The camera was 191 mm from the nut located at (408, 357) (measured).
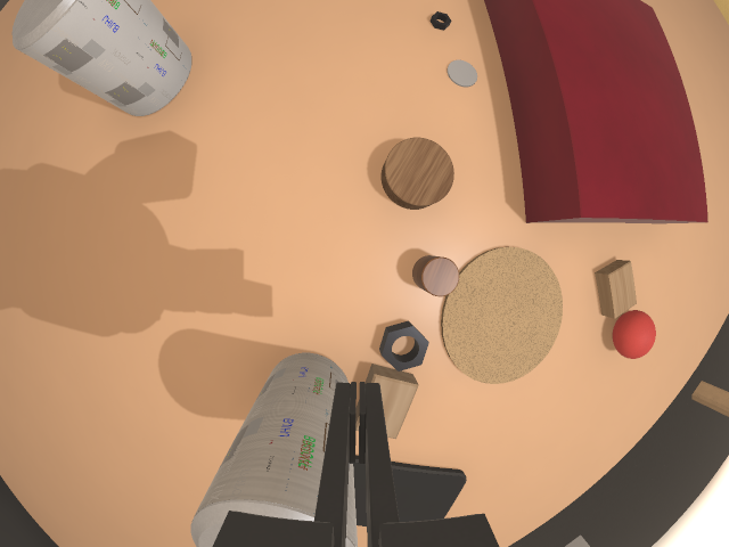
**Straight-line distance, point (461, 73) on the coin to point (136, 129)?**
234 mm

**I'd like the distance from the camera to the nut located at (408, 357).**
191 mm

